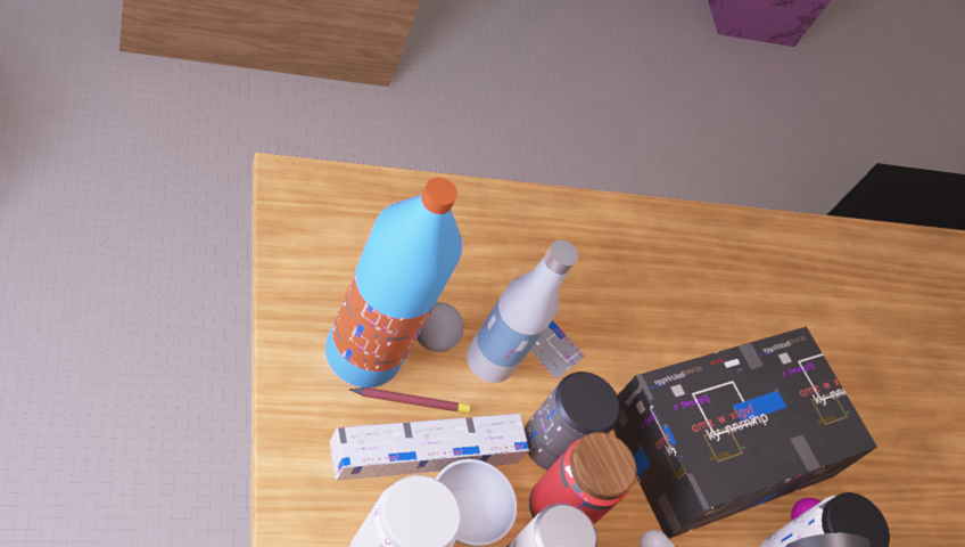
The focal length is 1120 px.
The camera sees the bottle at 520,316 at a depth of 46.2 inches.
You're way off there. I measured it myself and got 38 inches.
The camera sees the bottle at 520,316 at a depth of 38 inches.
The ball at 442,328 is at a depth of 40.2 inches.
